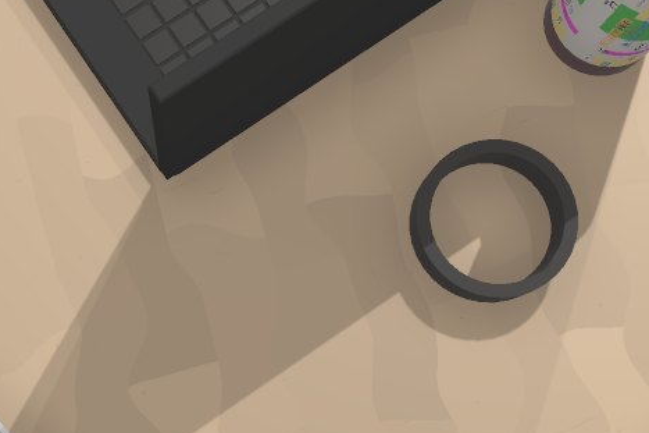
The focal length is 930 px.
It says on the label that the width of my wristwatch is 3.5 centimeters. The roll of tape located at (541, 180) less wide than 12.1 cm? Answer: yes
